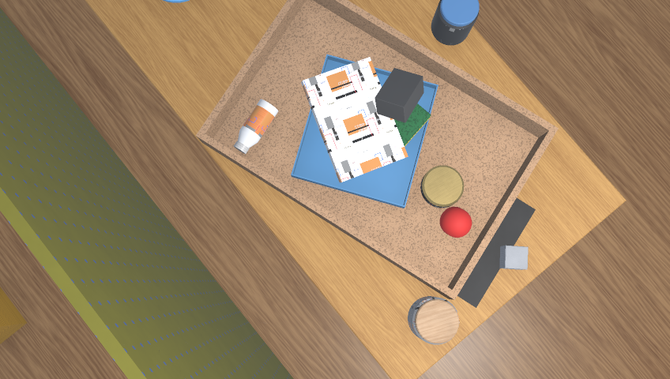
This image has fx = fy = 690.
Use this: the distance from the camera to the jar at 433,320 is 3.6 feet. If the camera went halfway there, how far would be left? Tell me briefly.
Going by the figure you gave, it's 1.8 feet.
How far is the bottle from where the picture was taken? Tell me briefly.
The camera sees the bottle at a depth of 3.9 feet.
